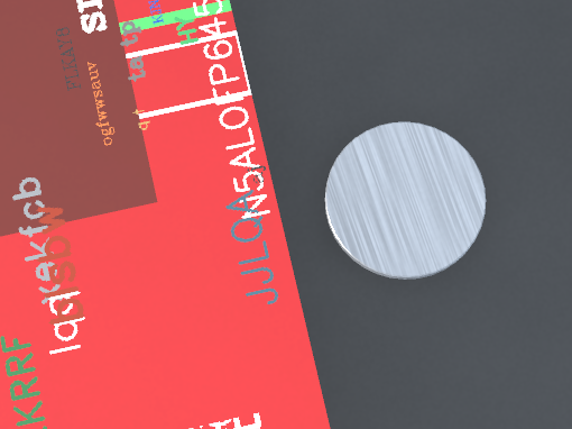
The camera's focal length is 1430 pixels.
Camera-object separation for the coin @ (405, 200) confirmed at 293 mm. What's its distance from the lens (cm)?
29.3 centimetres
